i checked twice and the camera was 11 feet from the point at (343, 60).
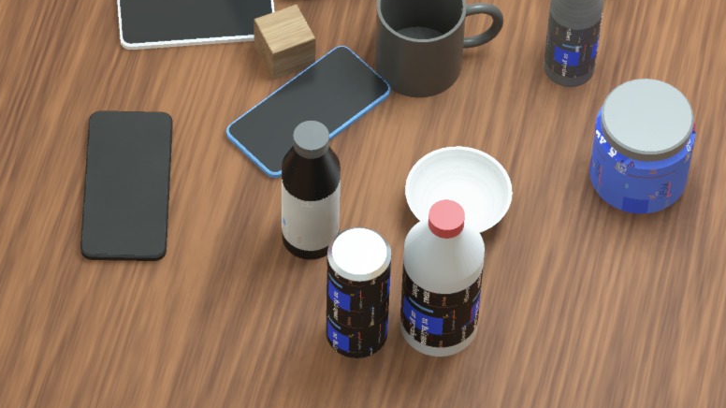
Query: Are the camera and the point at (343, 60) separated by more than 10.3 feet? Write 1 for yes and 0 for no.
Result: 1
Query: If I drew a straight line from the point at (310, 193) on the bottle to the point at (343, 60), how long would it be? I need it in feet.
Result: 0.9 feet
